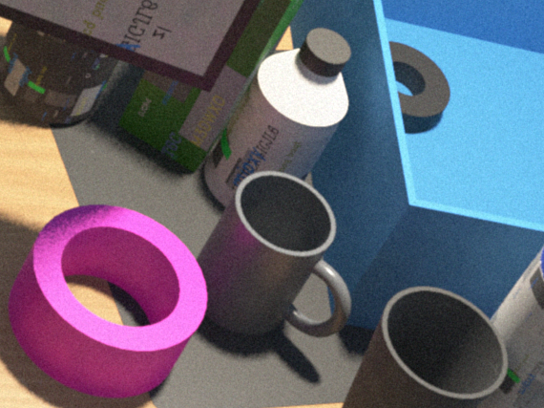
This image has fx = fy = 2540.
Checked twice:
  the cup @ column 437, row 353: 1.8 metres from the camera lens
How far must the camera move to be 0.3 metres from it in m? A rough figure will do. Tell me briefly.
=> That comes to 1.5 metres.
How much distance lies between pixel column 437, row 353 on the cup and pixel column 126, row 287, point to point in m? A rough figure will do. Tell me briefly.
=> From pixel column 437, row 353 on the cup to pixel column 126, row 287 it is 0.2 metres.
